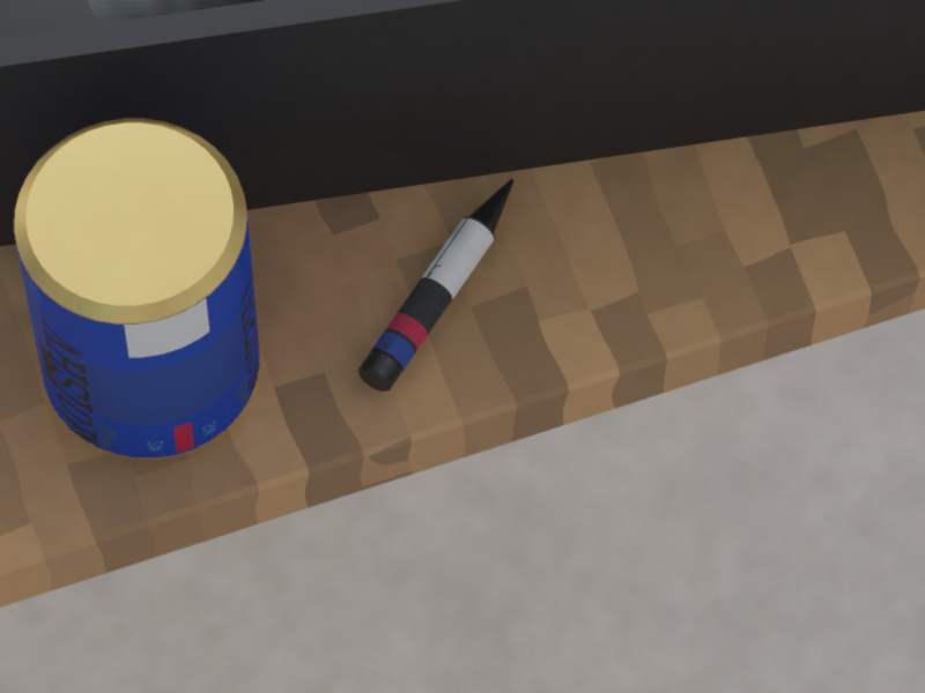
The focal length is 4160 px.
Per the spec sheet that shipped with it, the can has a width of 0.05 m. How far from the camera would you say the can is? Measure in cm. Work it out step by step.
Actual size = 5.0 cm, as given
Endpoints: (29, 305), (251, 271)
Apparent size = √((251 - 29)² + (305 - 271)²) = 225 px
Depth = focal length · actual size / apparent size = 4160 · 5.0 / 225 = 92.4 cm
